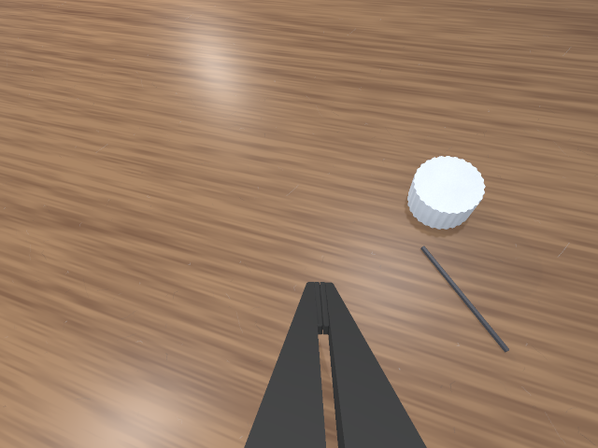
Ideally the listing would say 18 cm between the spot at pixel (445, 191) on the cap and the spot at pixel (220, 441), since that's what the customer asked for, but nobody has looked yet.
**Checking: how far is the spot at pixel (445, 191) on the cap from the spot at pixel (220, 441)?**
~19.2 cm.

